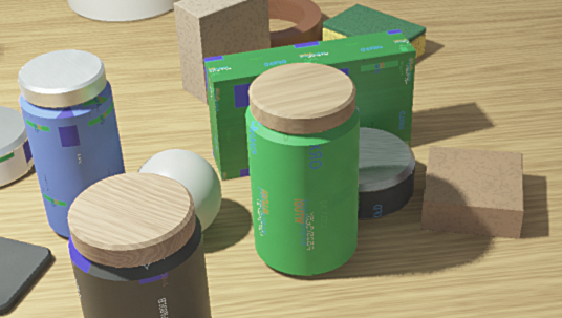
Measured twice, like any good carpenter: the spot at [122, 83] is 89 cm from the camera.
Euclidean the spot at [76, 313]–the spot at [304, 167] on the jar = 19 cm
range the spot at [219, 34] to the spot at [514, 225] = 31.5 cm
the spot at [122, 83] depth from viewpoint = 89 cm
